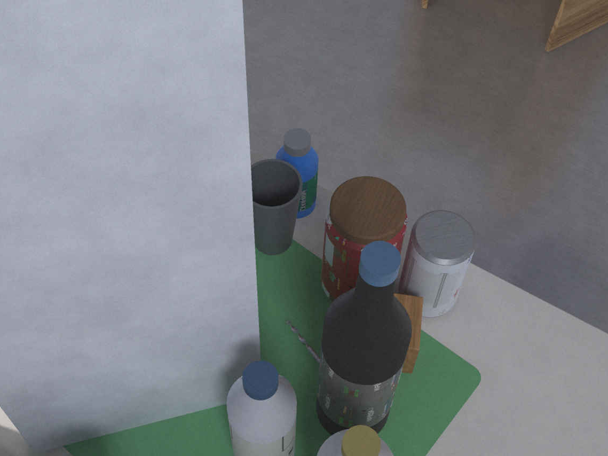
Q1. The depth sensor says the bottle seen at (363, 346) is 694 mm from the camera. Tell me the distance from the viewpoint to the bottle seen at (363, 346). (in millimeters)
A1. That's 694 mm.

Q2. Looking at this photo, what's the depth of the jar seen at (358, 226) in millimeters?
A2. The camera is 824 mm from the jar seen at (358, 226).

